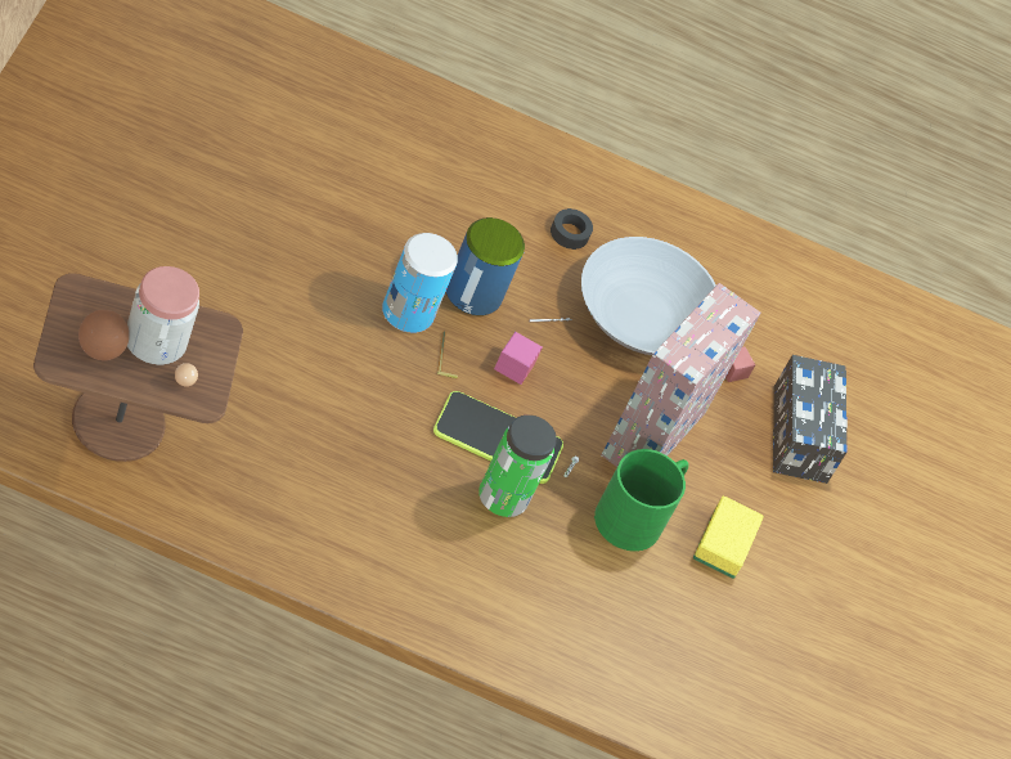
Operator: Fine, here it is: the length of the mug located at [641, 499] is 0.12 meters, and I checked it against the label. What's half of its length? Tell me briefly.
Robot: That comes to 0.06 meters.
